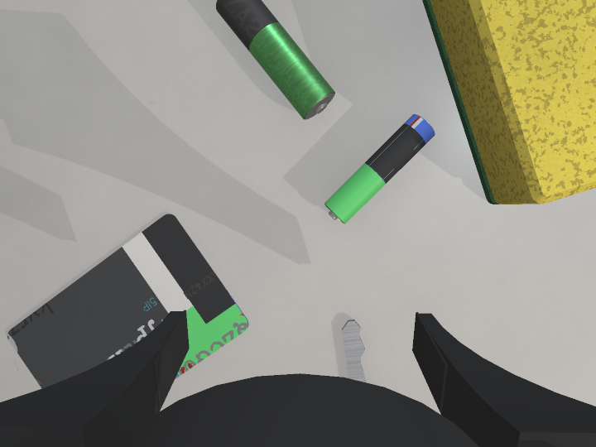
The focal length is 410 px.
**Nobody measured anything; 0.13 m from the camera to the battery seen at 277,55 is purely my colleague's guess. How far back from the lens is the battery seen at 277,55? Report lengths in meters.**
Roughly 0.135 m

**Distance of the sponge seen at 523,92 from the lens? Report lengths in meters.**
Roughly 0.108 m

